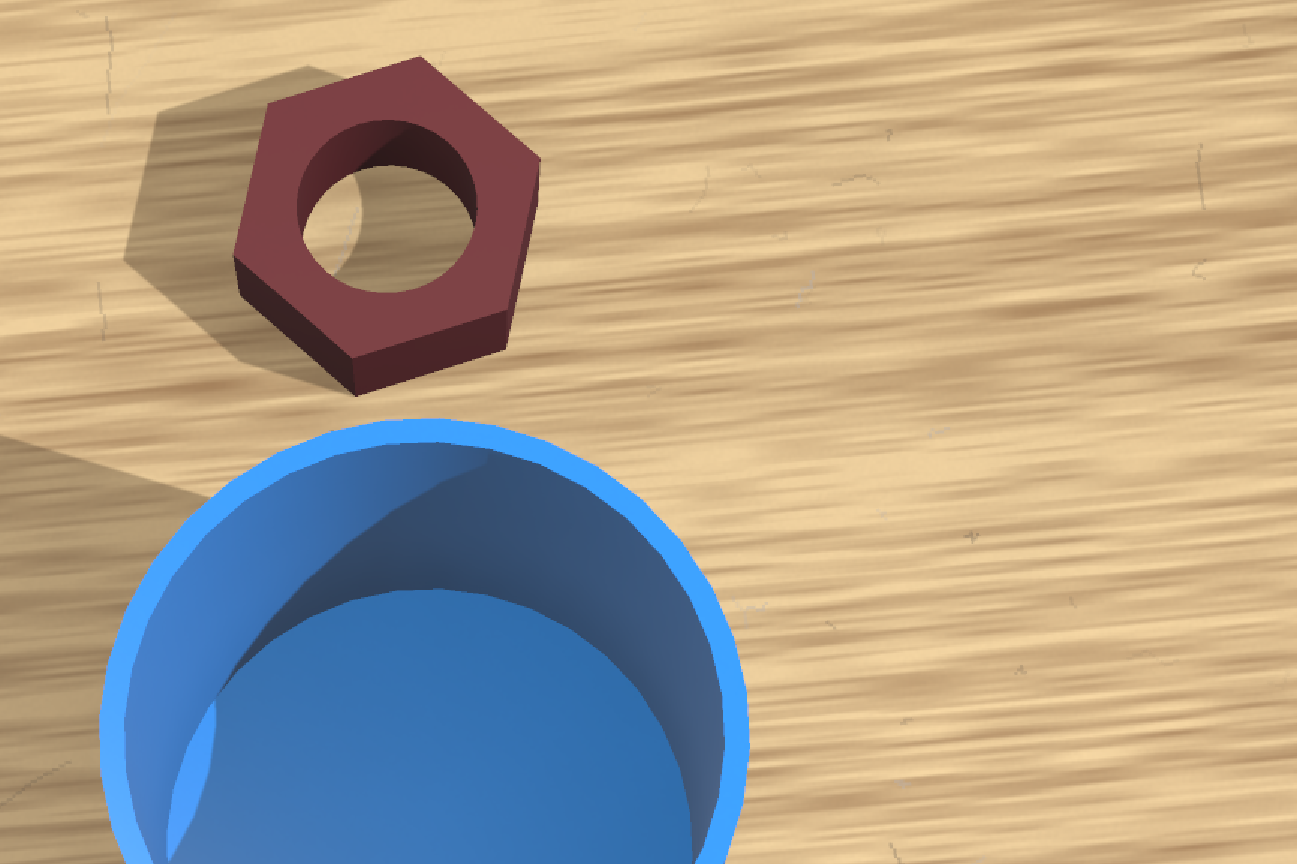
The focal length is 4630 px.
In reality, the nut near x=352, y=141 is 0.039 m wide.
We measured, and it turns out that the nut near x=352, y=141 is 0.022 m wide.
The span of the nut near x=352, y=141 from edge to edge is 0.022 m.
